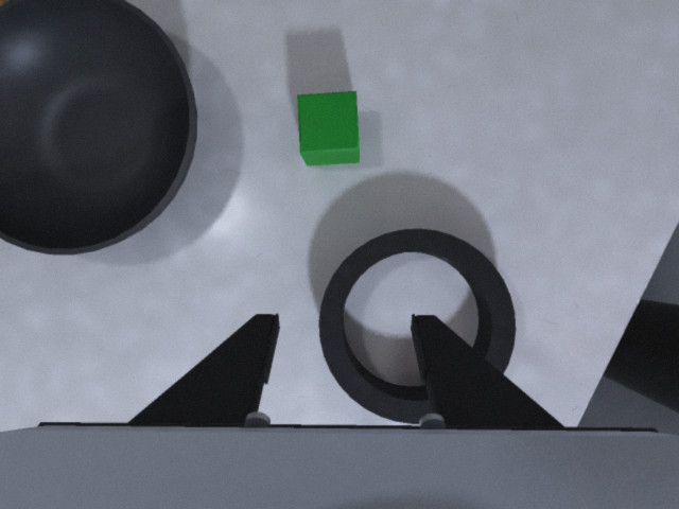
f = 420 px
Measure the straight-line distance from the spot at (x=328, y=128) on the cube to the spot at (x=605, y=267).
17 centimeters.

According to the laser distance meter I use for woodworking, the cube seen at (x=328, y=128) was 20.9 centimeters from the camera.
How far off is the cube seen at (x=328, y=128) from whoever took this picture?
20.9 centimeters.

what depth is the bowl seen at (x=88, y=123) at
24.2 centimeters.

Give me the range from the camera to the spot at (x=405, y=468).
6.9 centimeters.

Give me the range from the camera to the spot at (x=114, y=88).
24.1 centimeters.

